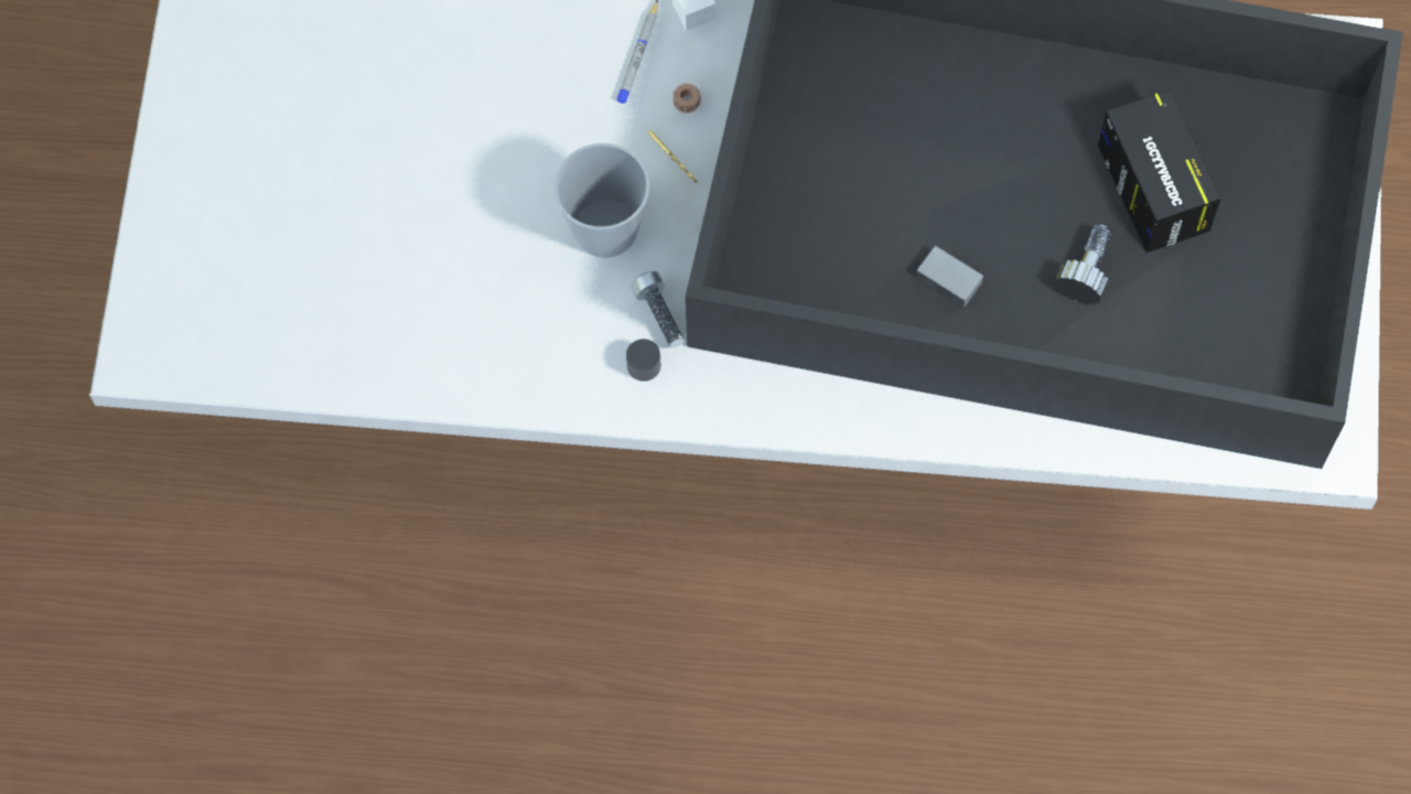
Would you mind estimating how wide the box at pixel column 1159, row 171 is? 0.08 m
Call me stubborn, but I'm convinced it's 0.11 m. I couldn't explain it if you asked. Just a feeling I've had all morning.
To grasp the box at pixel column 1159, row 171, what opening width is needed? 0.08 m
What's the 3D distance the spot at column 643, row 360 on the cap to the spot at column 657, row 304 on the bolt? 0.06 m
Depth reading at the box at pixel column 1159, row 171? 2.9 m
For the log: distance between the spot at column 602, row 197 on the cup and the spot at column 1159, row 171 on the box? 0.53 m
